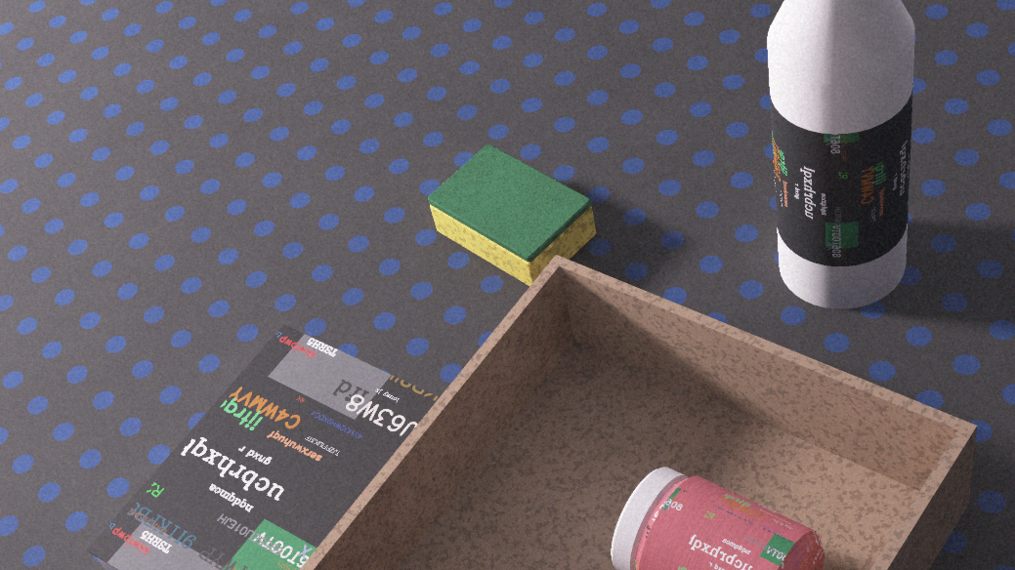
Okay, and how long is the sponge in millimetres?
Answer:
About 100 mm.
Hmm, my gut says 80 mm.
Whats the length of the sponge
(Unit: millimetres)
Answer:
About 100 mm.
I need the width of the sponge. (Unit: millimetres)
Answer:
About 68 mm.
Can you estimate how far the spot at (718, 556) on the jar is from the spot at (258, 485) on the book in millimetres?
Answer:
About 282 mm.
